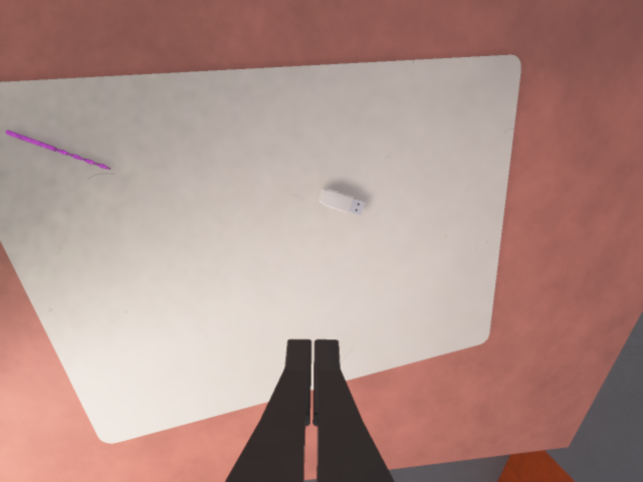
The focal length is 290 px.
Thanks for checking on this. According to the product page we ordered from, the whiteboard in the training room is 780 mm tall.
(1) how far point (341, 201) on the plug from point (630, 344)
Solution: About 2627 mm
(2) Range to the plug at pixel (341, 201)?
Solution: About 239 mm
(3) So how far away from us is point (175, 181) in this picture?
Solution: About 214 mm
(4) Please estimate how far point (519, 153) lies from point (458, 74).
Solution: About 102 mm
